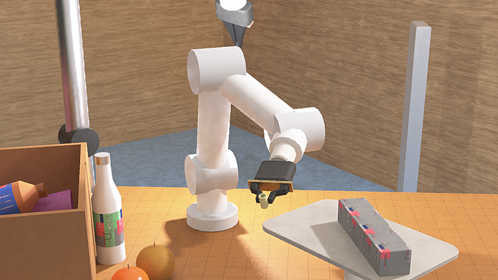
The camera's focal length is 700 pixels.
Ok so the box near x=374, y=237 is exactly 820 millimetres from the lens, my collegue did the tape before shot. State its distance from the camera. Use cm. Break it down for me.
Distance = 82.0 cm (given)
No estimate is needed, so the answer is 82.0 cm.
